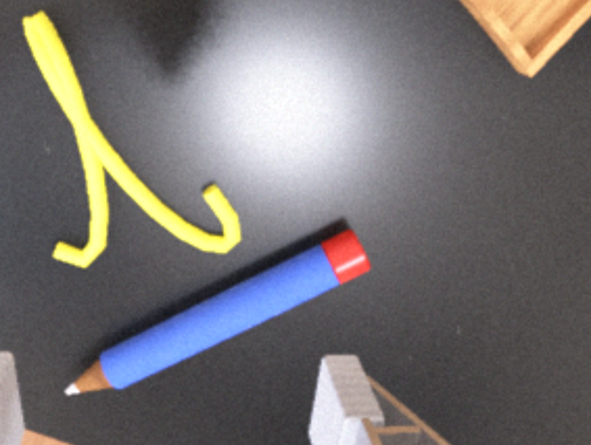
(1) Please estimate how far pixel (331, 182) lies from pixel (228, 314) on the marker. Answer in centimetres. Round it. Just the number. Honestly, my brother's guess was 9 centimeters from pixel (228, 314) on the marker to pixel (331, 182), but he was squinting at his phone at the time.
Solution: 7
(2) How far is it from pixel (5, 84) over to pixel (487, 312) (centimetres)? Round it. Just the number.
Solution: 24
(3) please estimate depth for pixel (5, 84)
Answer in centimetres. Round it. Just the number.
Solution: 21
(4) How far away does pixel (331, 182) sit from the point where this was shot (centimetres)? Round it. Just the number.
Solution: 25
